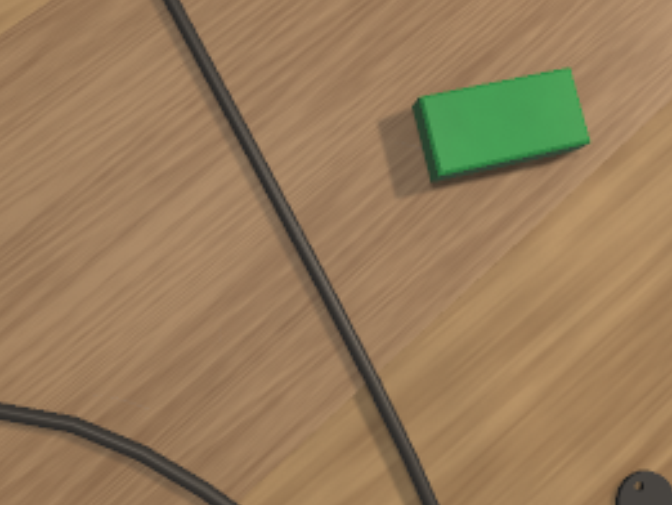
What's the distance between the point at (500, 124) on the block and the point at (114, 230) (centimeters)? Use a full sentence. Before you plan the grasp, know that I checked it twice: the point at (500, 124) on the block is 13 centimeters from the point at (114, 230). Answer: Measured point to point, the point at (500, 124) on the block and the point at (114, 230) are 13 centimeters apart.
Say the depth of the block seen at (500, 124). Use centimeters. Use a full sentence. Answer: The block seen at (500, 124) is at a depth of 30.3 centimeters.
